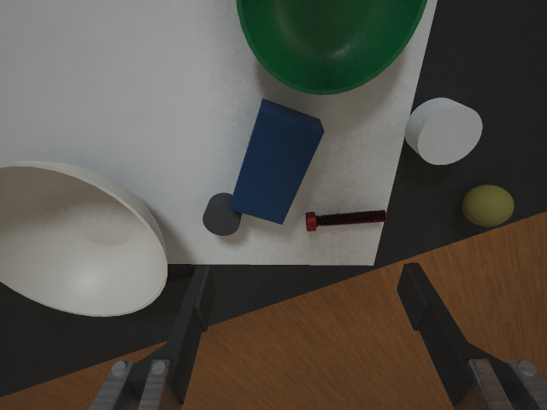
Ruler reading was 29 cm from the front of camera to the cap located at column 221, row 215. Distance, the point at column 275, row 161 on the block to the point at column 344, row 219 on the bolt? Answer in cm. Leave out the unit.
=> 11
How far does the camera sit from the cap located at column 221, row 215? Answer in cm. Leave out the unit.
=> 29
